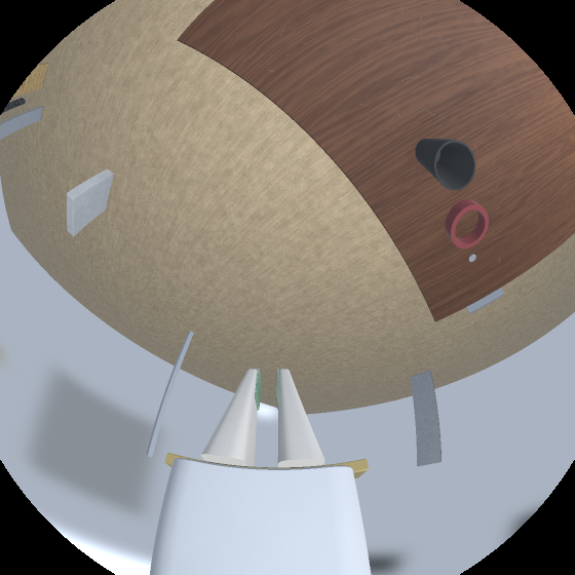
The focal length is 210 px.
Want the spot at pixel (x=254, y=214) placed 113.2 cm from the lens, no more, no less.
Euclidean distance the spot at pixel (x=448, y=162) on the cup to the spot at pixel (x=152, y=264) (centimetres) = 198.2
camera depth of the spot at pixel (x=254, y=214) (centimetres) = 116.6
